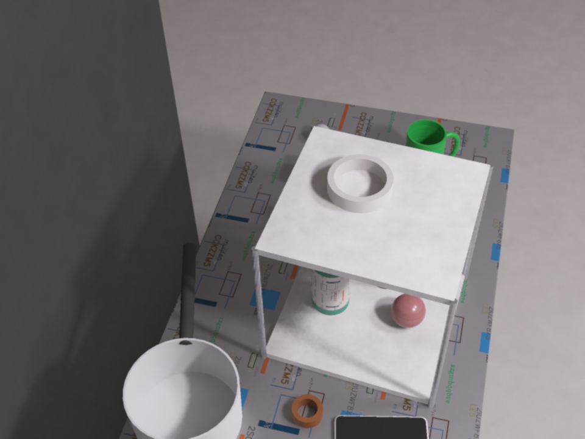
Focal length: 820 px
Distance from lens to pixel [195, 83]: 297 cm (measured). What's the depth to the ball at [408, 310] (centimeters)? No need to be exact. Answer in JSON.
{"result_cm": 131}
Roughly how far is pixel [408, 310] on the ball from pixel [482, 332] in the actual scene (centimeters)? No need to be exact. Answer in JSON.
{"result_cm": 14}
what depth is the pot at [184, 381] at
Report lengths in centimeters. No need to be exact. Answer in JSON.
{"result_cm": 130}
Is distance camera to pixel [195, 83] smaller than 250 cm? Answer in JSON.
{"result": false}
